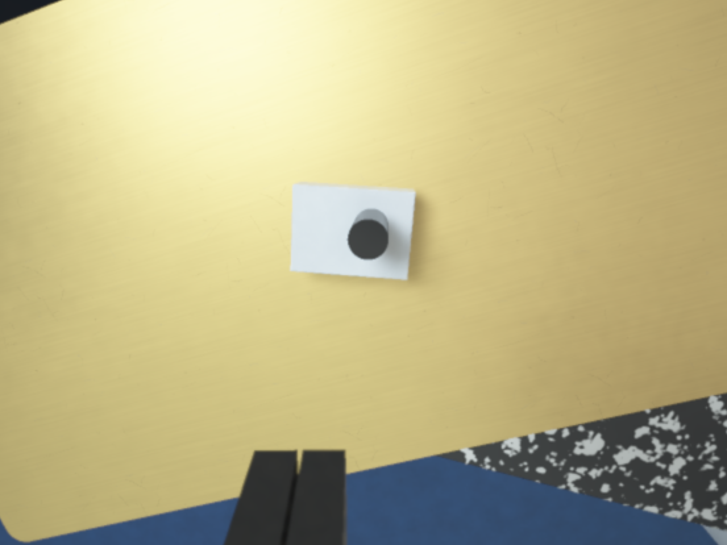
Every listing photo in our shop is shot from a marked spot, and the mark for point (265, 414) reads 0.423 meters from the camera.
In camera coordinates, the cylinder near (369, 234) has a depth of 0.293 meters.
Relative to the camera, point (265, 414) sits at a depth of 0.423 meters.
